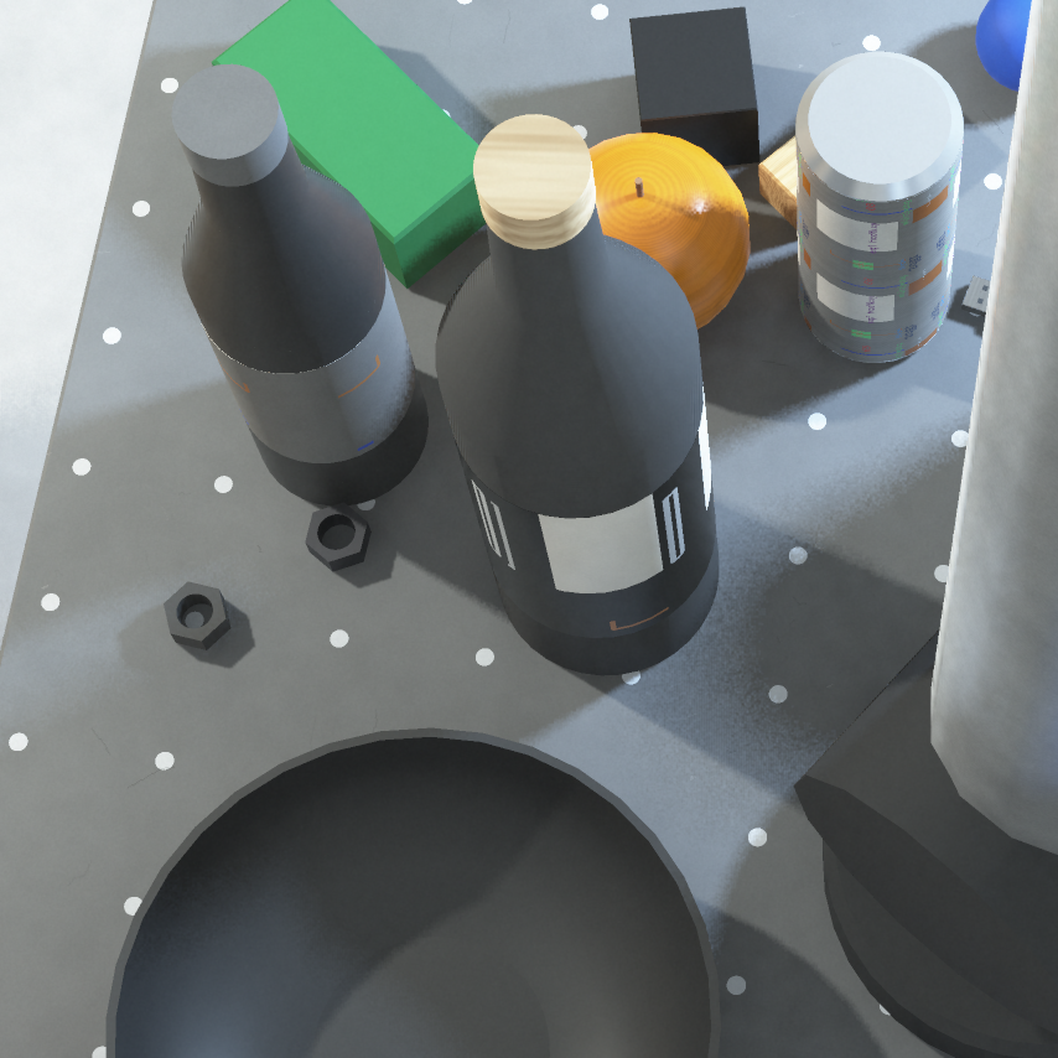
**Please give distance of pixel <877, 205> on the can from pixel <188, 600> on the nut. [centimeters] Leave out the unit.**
28

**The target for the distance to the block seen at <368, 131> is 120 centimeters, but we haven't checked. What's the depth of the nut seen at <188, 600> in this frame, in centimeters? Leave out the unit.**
108

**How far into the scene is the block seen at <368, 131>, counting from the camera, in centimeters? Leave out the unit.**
110

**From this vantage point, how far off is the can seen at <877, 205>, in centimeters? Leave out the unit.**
99

